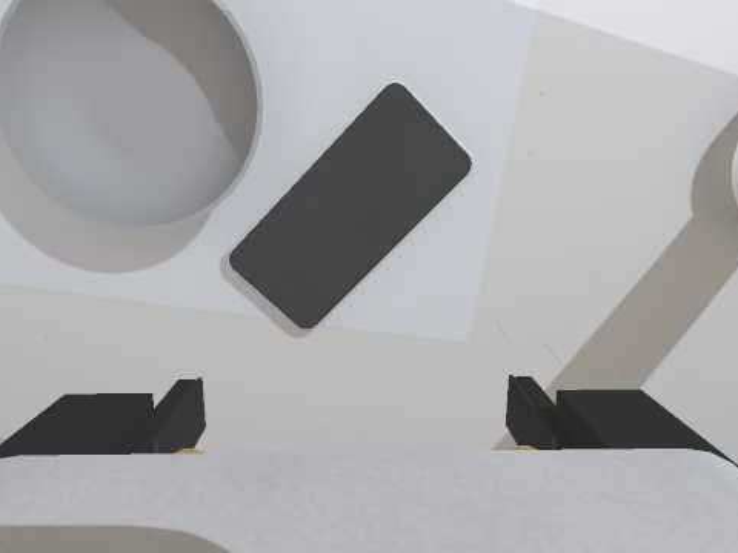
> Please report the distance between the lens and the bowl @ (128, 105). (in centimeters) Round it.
29 centimetres
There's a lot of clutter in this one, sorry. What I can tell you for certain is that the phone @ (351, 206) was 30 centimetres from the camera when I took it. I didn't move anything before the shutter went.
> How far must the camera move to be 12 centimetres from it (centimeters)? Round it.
18 centimetres
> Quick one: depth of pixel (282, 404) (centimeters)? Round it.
34 centimetres
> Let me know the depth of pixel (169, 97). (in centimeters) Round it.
29 centimetres
